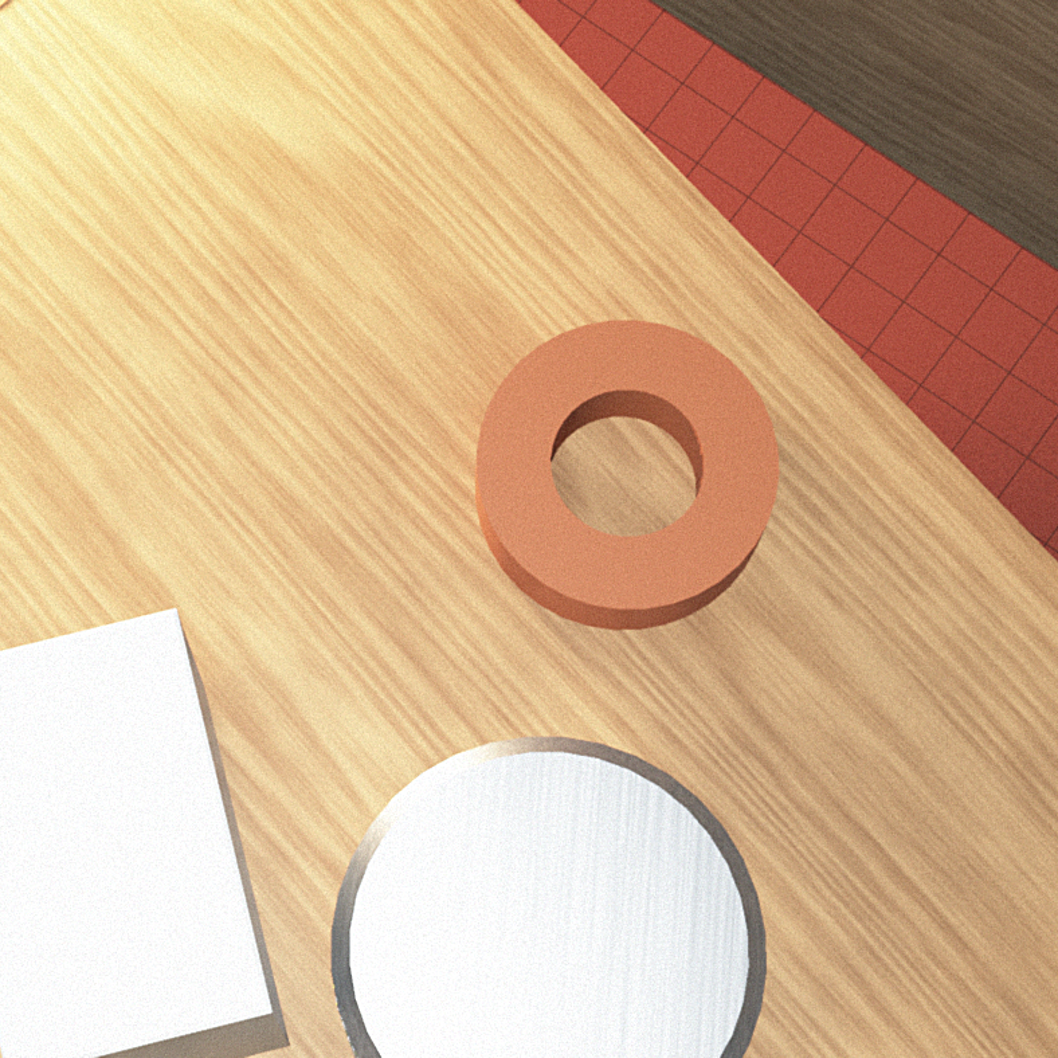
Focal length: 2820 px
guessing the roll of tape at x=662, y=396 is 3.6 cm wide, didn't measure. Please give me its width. 6.3 cm.
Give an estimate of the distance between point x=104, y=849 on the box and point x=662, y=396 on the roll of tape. 16 cm.
